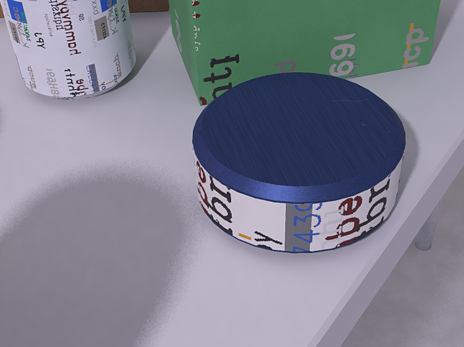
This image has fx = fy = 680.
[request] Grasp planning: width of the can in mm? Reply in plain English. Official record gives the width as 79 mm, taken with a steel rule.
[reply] 79 mm wide.
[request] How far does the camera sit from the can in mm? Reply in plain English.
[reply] That's 254 mm.
